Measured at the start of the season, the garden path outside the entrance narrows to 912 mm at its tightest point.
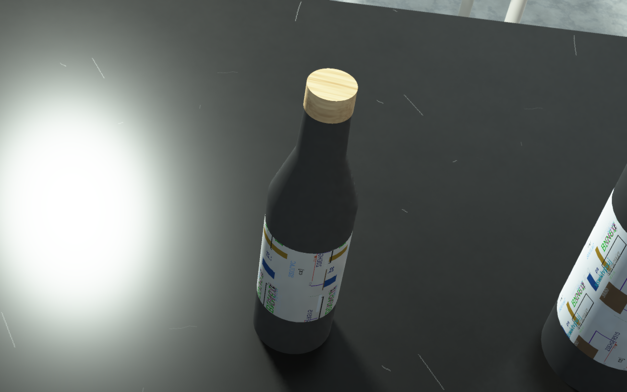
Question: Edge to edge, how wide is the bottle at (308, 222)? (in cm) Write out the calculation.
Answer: Distance from the camera ≈ 56.8 cm
Edge pixels: (266, 201), (354, 220)
Apparent size = √((354 - 266)² + (220 - 201)²) = 90 px
Focal length ≈ 880 px
Real size = distance from the camera × apparent size / focal length = 56.8 × 90 / 880 = 5.8 cm
